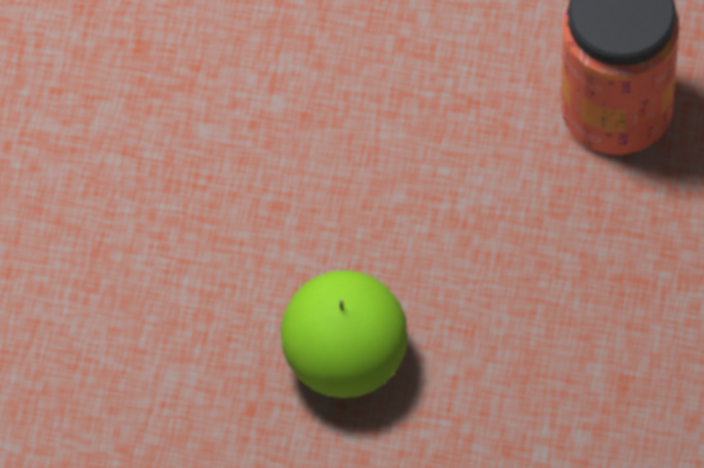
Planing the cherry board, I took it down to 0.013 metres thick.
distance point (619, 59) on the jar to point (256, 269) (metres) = 0.28
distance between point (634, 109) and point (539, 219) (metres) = 0.1
